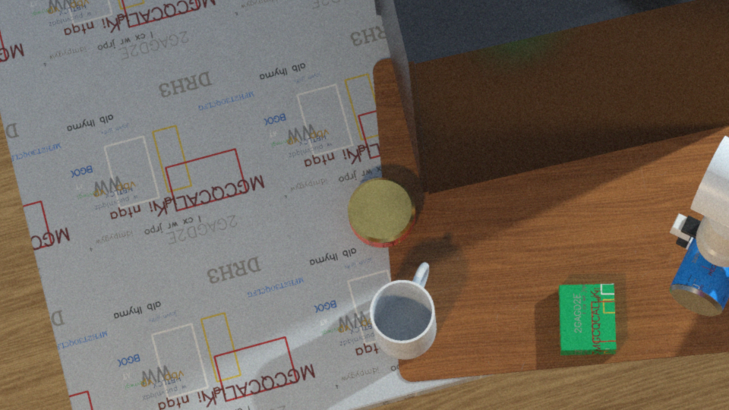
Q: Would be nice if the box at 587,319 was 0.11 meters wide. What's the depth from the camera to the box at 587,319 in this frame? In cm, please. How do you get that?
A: True size ≈ 6.8 cm
Opposite edges: (560, 320), (614, 318)
Size in the image = √((614 - 560)² + (320 - 318)²) = 54 px
Focal length ≈ 3000 px
Distance = focal length × true size / size in the image = 3000 × 6.8 / 54 = 377.8 cm
